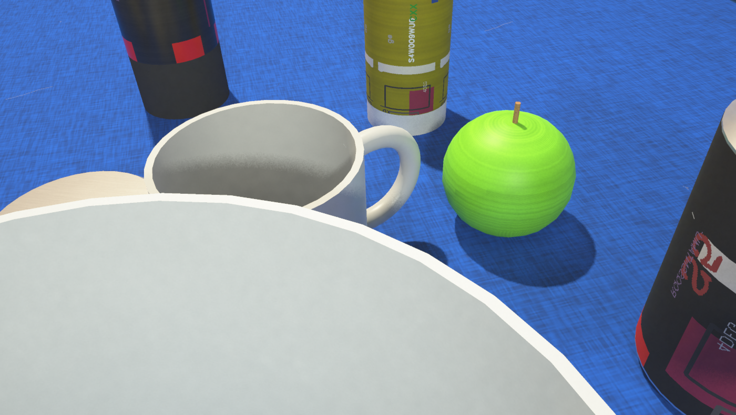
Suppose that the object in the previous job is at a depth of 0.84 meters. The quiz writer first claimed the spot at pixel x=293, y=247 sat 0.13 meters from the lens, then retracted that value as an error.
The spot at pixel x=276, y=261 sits 0.15 meters from the camera.
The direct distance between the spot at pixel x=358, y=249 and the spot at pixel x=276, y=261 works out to 0.026 meters.
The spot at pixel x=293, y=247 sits 0.145 meters from the camera.
